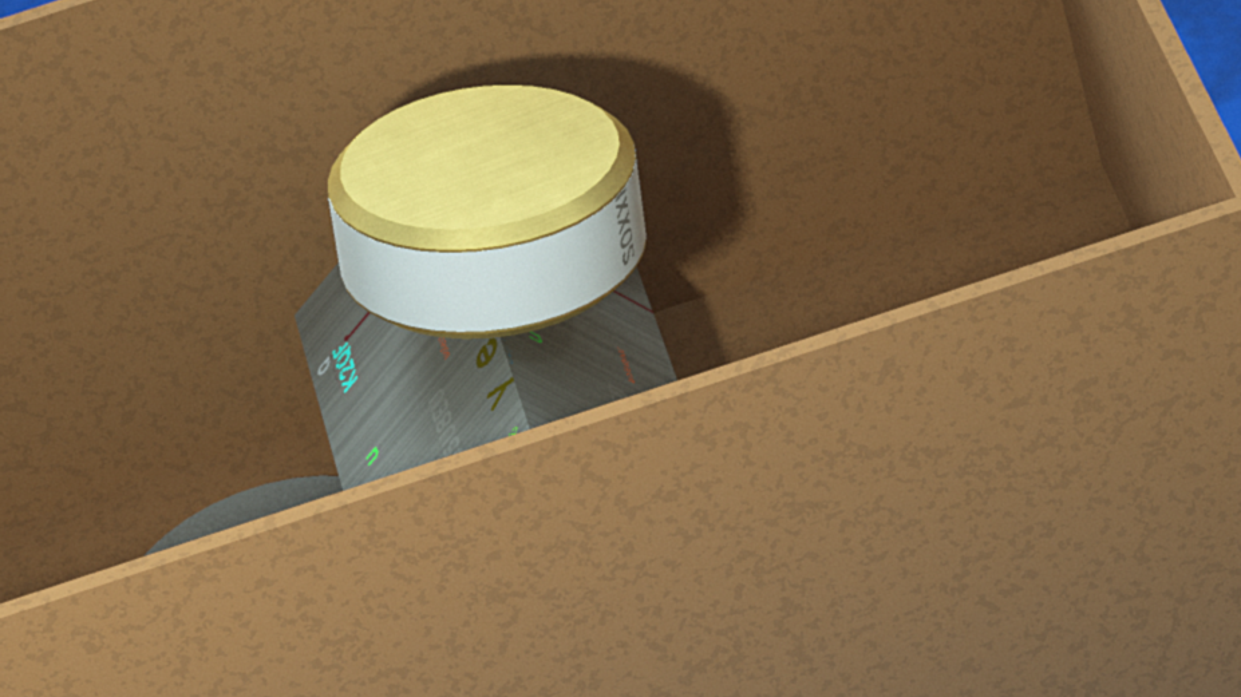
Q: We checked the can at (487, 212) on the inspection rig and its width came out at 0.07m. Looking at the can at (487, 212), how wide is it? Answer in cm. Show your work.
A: Physical span ~ 7.0 cm (as stated)
So the width is 7.0 cm.
